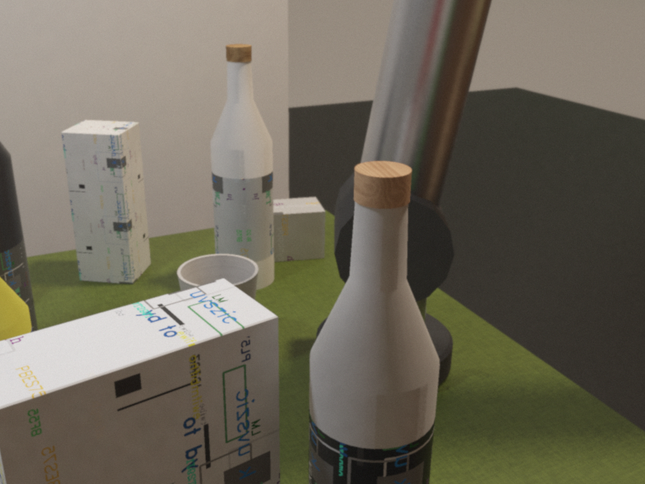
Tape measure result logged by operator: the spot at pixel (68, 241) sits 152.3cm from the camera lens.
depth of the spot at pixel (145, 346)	47.7cm.
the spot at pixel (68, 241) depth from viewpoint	152.3cm.
